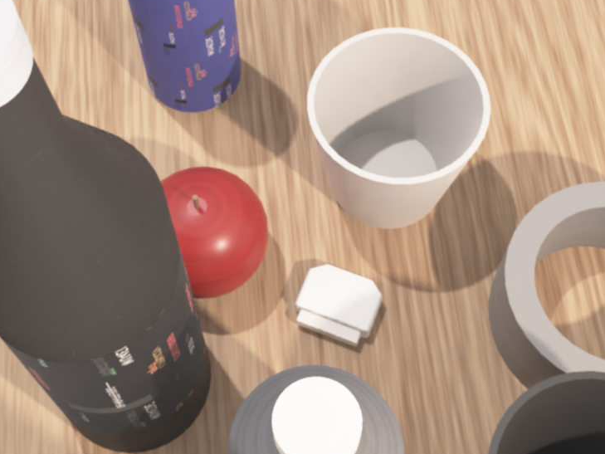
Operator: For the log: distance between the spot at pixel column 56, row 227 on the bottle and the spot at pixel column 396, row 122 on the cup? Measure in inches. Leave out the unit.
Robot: 11.4
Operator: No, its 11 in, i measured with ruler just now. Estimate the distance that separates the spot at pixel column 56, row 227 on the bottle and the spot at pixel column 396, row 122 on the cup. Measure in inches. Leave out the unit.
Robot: 11
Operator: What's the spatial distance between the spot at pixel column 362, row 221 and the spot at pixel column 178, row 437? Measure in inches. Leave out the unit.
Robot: 5.5
